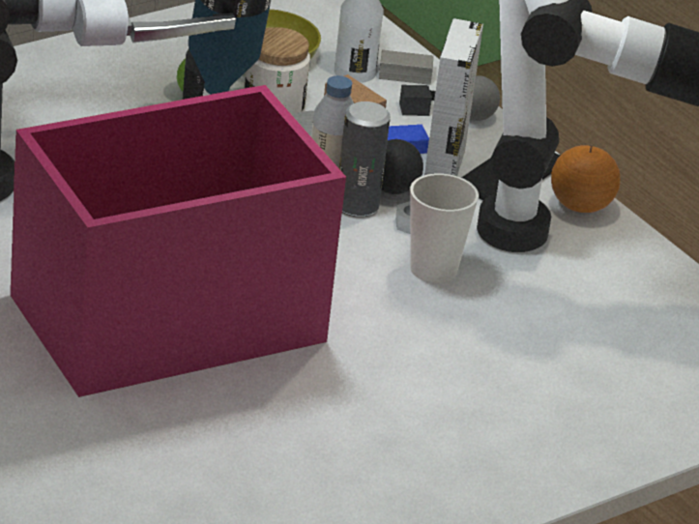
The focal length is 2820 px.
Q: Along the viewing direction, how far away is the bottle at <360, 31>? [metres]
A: Approx. 3.58 metres.
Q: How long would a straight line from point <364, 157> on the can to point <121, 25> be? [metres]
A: Approx. 0.33 metres.
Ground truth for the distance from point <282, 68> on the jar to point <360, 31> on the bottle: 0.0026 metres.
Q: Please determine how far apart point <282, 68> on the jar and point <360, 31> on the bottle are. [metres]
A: About 0.15 metres, going by the photo. Is 0.0026 metres a typo?
